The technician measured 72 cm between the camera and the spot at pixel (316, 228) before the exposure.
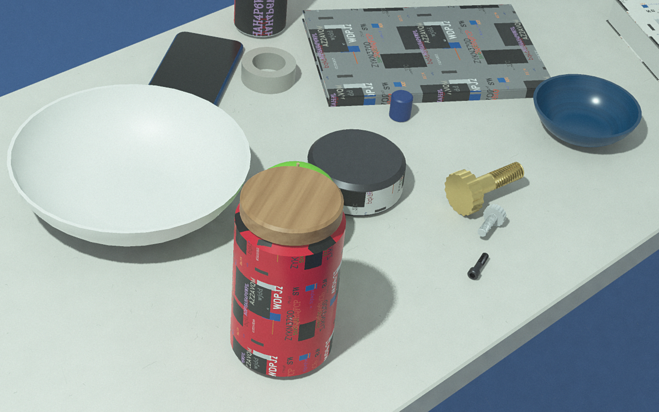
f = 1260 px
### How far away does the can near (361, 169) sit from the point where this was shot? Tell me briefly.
Depth: 91.6 cm.

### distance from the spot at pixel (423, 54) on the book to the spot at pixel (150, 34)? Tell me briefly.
130.4 cm

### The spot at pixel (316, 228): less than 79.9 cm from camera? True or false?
True

